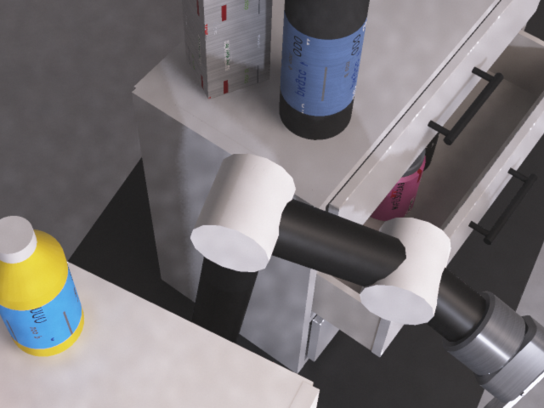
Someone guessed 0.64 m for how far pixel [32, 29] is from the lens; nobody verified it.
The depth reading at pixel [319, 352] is 1.25 m.
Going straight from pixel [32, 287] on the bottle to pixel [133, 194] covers 0.78 m.
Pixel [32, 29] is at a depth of 2.76 m.
